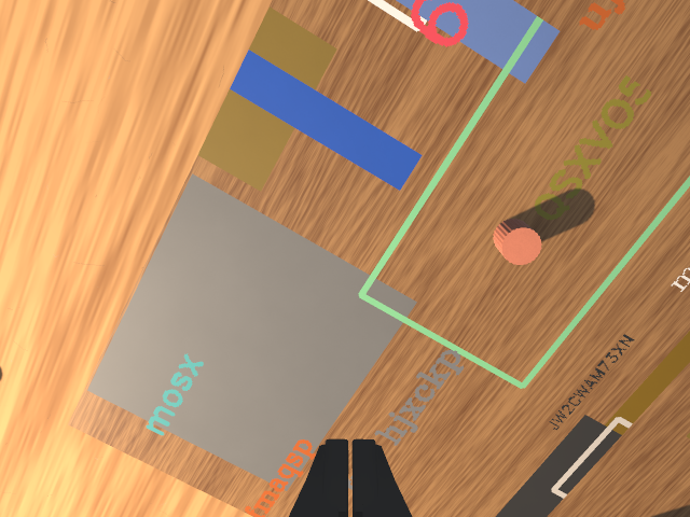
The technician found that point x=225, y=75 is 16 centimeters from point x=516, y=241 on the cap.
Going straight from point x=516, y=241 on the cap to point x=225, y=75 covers 16 centimeters.
